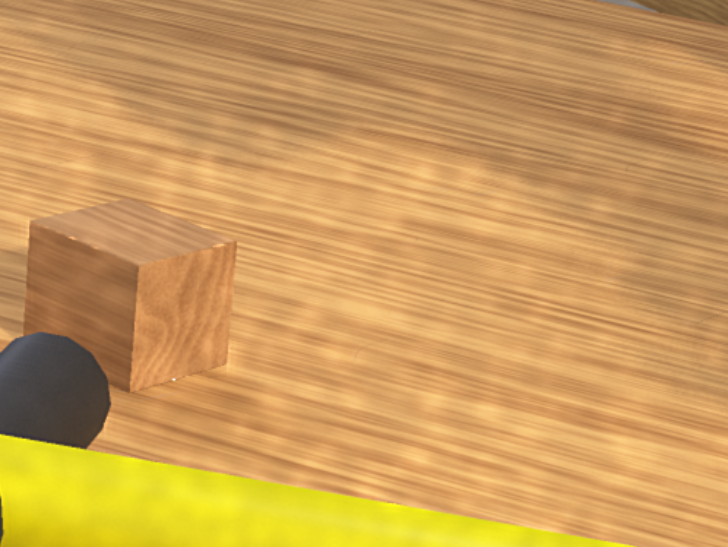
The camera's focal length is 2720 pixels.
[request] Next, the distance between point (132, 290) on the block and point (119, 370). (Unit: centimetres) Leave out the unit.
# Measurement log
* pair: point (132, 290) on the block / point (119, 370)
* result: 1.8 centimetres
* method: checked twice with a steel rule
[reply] 1.8
